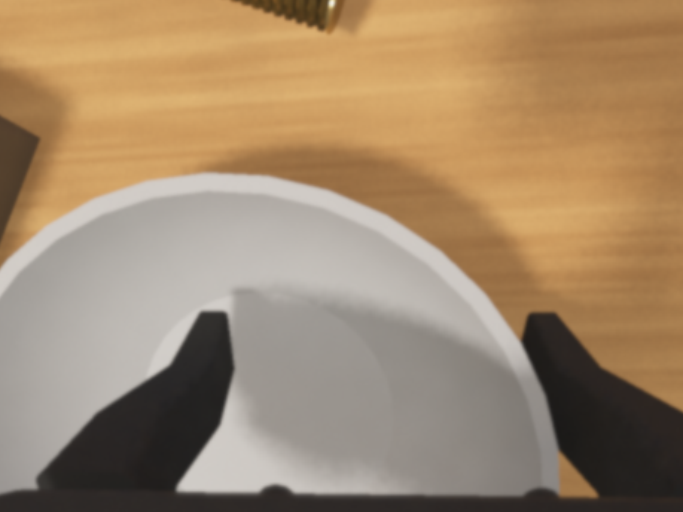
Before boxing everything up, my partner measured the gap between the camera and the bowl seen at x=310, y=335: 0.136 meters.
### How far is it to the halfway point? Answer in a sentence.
That comes to 0.068 meters.

